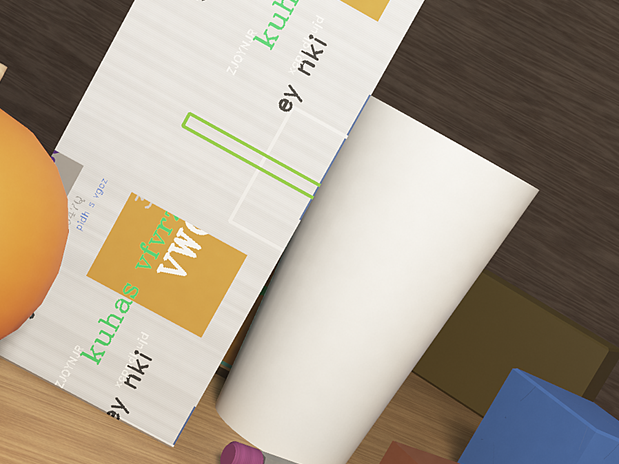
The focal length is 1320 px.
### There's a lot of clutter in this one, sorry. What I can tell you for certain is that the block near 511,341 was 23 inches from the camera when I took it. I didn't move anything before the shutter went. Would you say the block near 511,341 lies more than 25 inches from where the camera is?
no

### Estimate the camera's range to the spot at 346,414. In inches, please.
~14.2 inches

